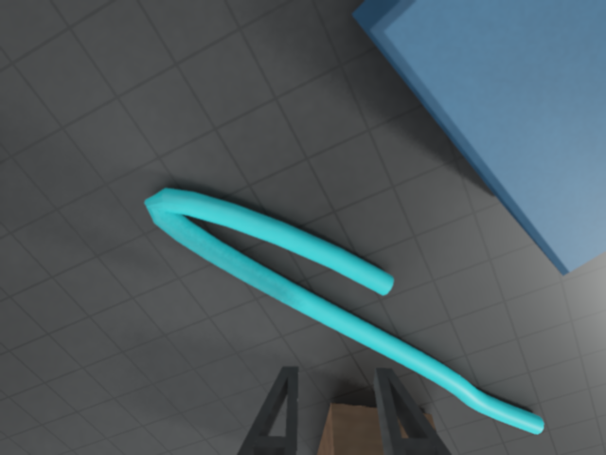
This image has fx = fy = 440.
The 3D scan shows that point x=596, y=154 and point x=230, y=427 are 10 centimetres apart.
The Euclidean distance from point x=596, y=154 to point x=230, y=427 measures 10 centimetres.
